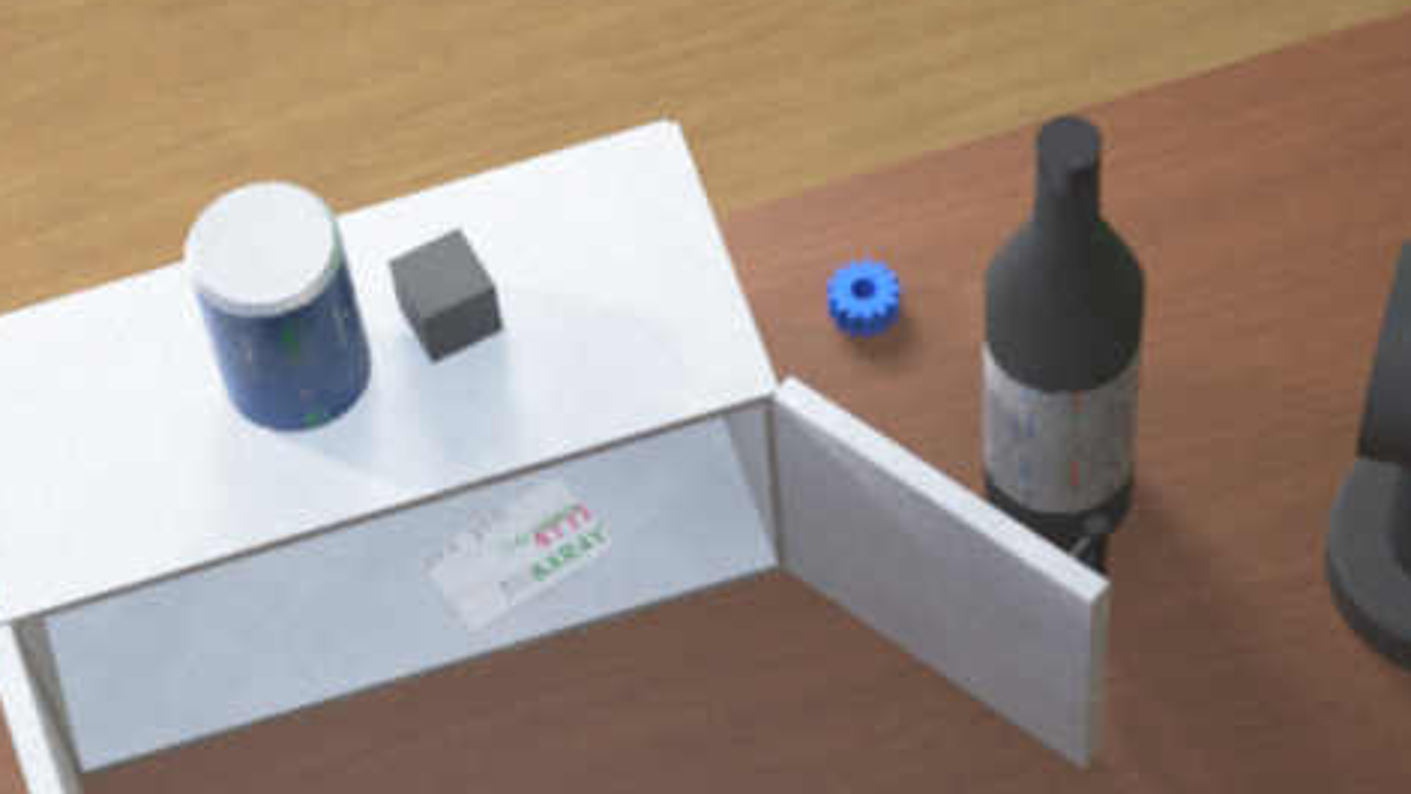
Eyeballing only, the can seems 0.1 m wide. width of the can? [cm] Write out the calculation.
Distance from the camera ~ 181.5 cm
Endpoints: (208, 330), (354, 286)
Size in the image = sqrt((354 - 208)**2 + (330 - 286)**2) = 152 px
Focal length ~ 3930 px
Actual size = distance from the camera * size in the image / focal length = 181.5 * 152 / 3930 = 7.0 cm
